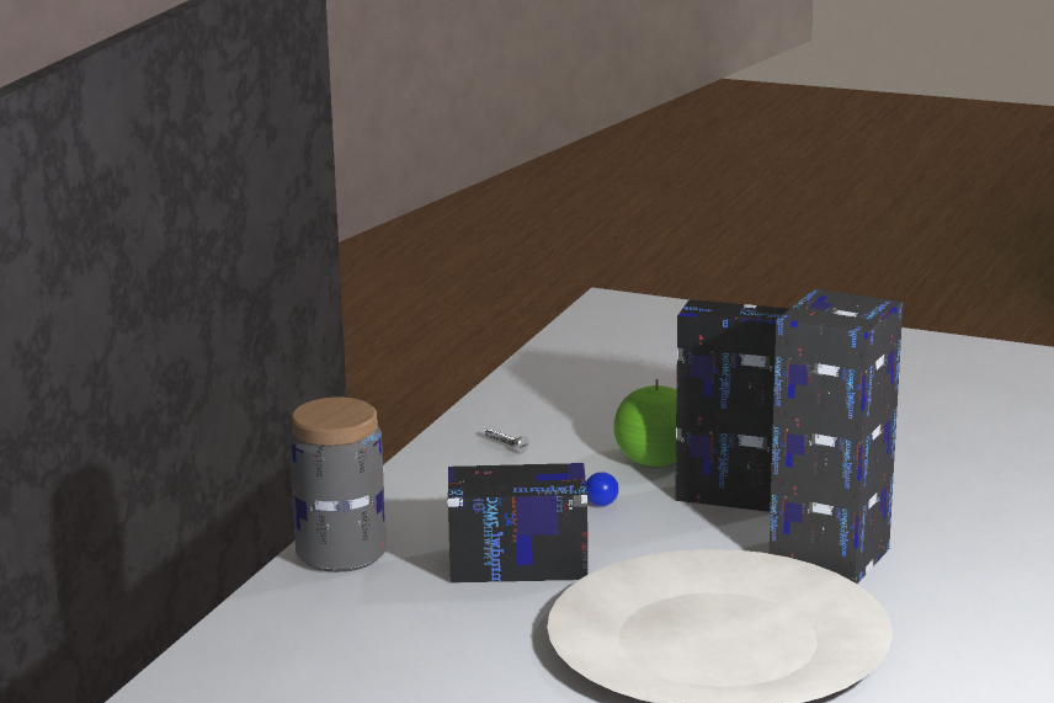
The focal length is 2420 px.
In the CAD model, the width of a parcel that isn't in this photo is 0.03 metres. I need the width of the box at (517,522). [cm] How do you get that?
Distance from the camera ≈ 198.5 cm
Edge pixels: (448, 524), (586, 521)
Size in the image = √((586 - 448)² + (524 - 521)²) = 138 px
True size = distance from the camera × size in the image / focal length = 198.5 × 138 / 2420 = 11.3 cm
